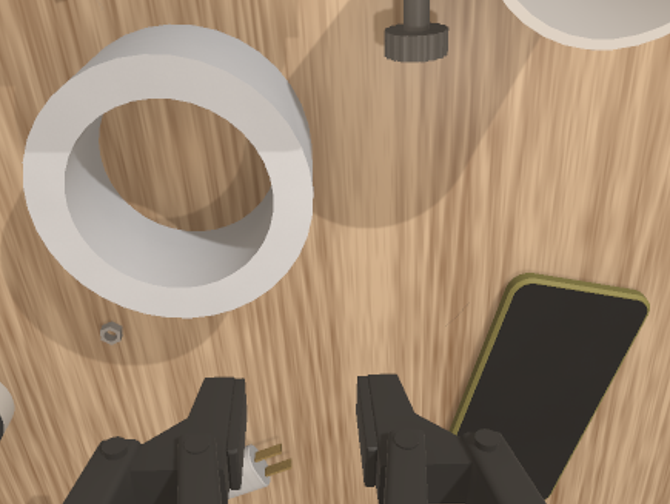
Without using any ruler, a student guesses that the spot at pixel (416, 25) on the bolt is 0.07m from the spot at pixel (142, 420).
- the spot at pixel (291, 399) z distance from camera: 0.359m.
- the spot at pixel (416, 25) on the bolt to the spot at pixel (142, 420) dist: 0.247m.
